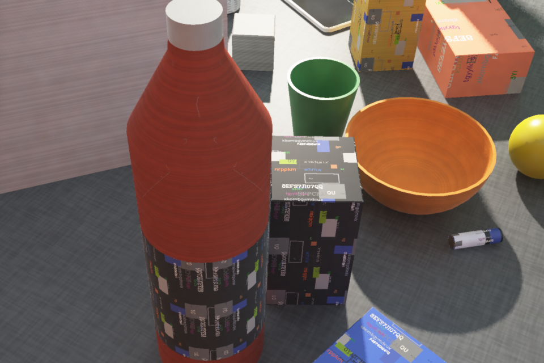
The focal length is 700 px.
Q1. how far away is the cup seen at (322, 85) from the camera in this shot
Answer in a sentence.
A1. I'd say 762 millimeters.

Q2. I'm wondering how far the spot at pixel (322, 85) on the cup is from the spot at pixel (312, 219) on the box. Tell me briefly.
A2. roughly 265 millimeters

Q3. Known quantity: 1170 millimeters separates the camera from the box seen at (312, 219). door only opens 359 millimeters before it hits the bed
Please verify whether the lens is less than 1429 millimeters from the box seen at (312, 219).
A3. yes

